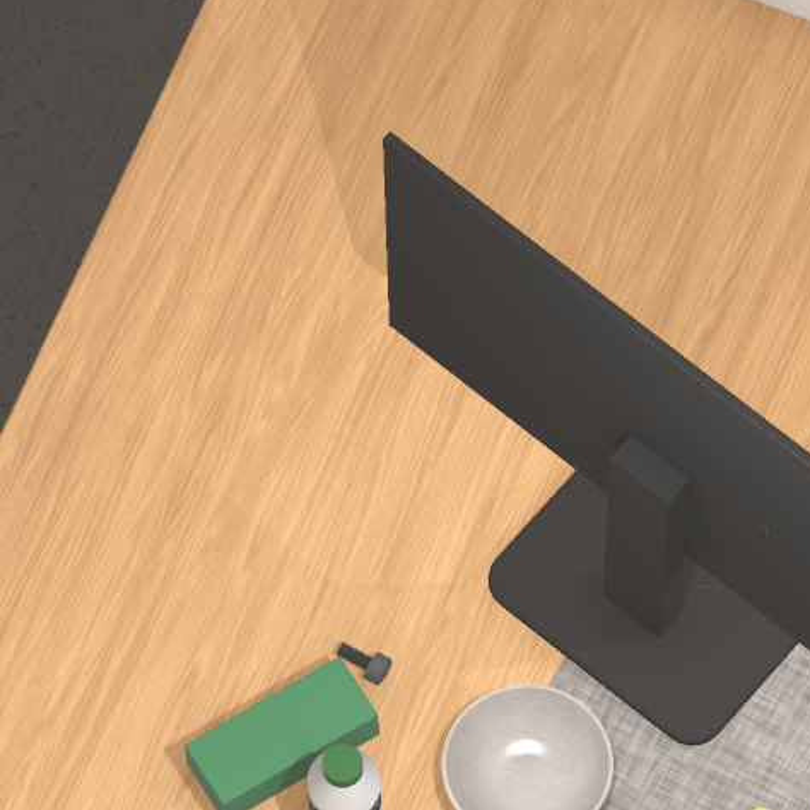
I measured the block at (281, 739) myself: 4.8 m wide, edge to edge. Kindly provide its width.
I think there's been a mix-up: it looks like 0.06 m, not 4.8 m.
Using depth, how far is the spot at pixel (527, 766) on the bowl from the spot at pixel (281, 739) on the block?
0.19 m
